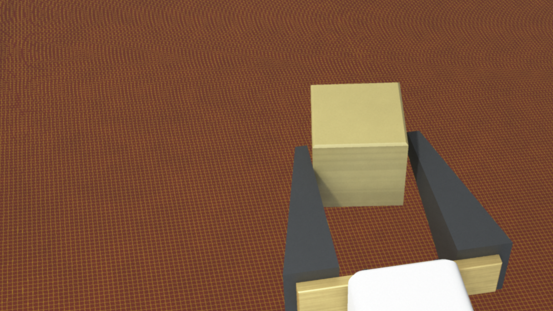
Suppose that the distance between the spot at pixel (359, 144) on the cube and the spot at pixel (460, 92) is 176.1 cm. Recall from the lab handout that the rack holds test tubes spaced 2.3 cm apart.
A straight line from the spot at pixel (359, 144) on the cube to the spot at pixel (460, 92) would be 176.1 cm long.
